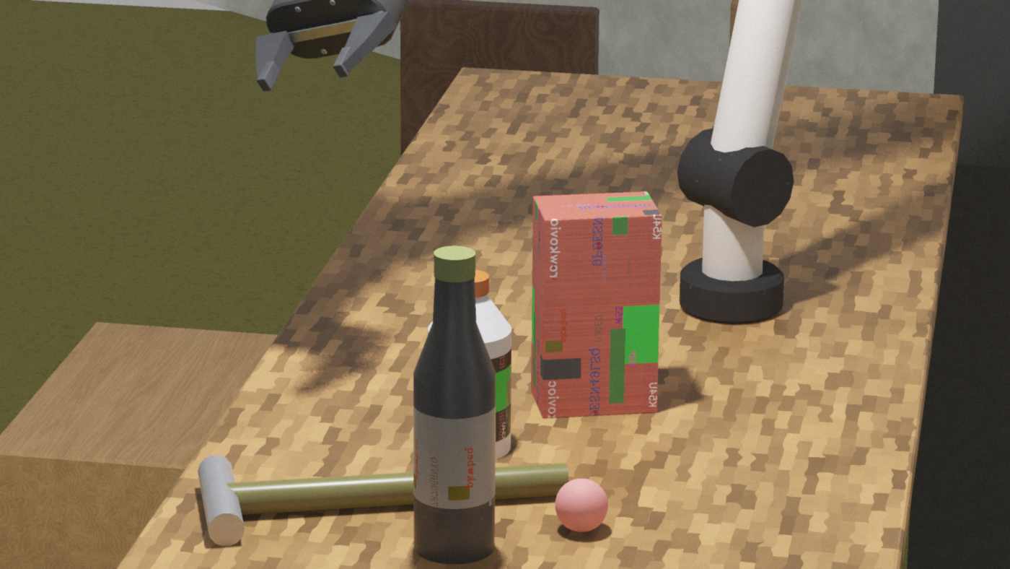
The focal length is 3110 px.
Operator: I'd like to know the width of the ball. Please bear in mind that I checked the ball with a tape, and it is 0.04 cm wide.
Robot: 0.04 cm can't be right. It looks like about 0.04 m.
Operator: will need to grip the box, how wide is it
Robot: That'd be about 0.1 m.
